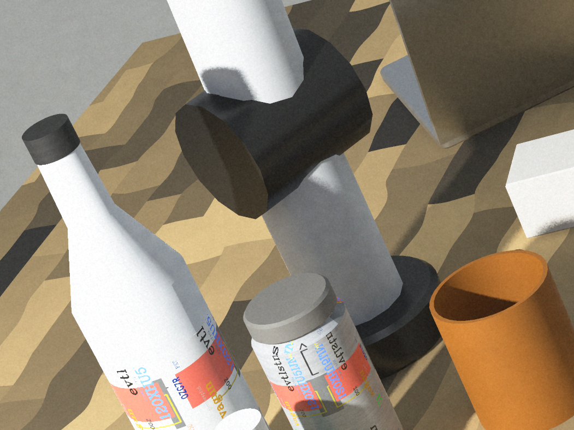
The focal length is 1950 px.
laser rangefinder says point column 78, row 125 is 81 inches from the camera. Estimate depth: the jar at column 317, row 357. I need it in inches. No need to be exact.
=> Depth: 46 inches.
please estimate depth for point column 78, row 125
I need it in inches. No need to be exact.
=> 81 inches from the camera.
